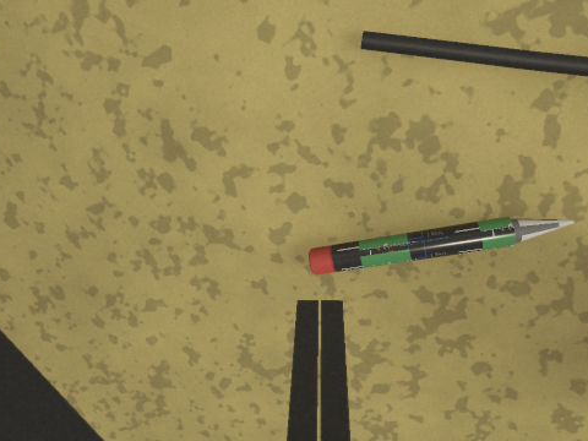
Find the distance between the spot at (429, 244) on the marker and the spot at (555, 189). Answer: Approximately 0.06 m.
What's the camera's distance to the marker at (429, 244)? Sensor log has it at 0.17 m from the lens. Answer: You said it's 0.17 m.
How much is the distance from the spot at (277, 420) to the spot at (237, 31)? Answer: 0.22 m
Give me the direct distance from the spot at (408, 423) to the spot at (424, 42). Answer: I get 0.21 m.
